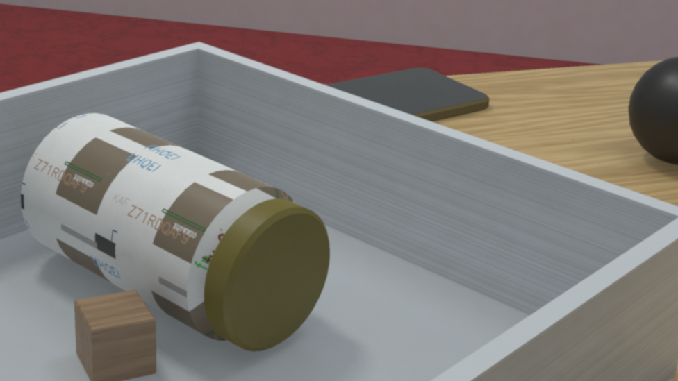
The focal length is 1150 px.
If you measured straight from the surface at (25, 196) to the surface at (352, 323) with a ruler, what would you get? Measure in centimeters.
Roughly 16 cm
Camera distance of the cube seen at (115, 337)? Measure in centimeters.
Roughly 44.9 cm
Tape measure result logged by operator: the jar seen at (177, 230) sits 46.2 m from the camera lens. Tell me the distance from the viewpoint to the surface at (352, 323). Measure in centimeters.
Roughly 51.1 cm
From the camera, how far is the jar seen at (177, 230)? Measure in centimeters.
I think there's been a mix-up: it looks like 46.2 cm, not 46.2 m.
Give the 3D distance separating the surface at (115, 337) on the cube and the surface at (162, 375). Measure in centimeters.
Roughly 2.8 cm
